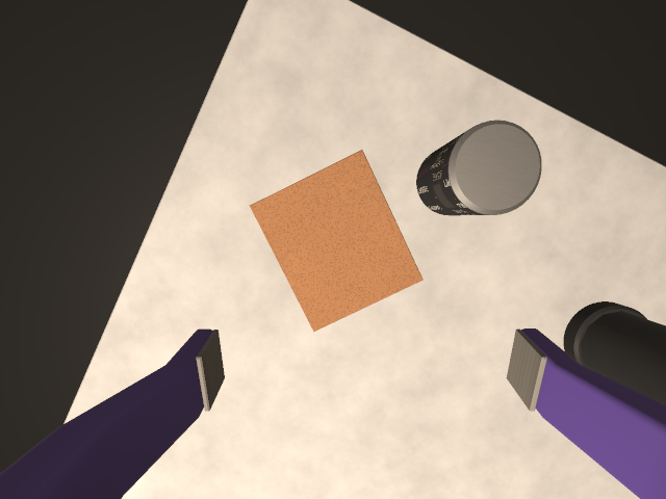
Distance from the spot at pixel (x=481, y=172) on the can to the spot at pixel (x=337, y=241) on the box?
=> 6.1 inches
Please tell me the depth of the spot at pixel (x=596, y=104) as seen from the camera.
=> 45.7 inches
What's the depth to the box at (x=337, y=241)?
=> 13.9 inches
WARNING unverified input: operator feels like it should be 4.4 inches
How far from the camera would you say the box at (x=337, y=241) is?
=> 13.9 inches
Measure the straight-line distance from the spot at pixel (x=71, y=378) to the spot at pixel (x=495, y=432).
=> 58.8 inches
